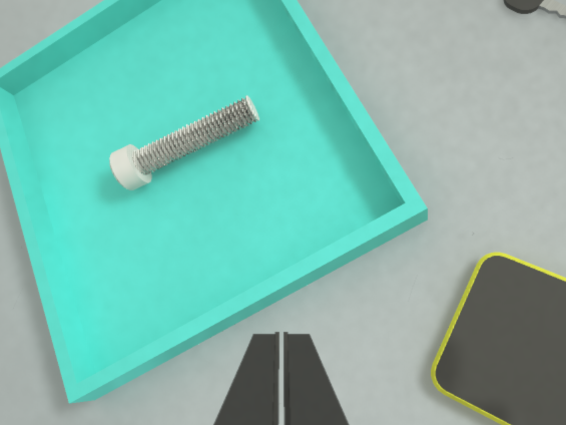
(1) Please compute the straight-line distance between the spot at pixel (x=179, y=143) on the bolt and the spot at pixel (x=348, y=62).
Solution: Estimated: 4.3 inches.
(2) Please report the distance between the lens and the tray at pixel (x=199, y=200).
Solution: Maybe 11.3 inches.
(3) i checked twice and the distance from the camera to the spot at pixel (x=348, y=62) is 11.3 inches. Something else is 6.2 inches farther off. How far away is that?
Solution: That comes to 17.5 inches.
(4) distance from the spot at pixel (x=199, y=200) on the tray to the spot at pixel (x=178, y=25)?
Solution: I get 5 inches.
